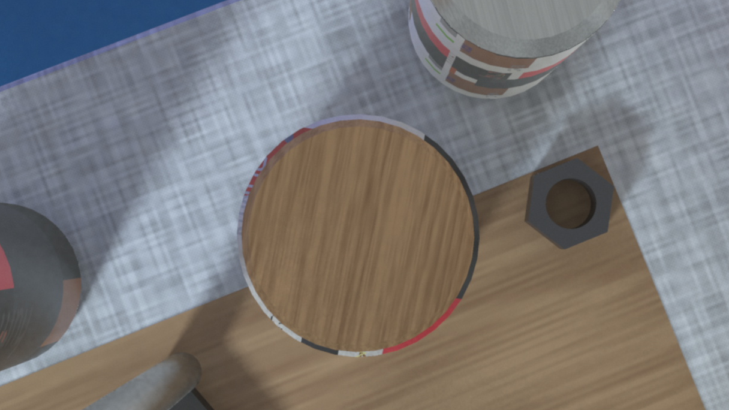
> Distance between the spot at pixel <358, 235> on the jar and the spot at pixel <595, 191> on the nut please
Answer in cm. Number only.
12.9
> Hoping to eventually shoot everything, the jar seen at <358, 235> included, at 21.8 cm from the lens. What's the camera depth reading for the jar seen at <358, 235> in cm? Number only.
42.1
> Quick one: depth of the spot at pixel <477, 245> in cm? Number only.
44.1
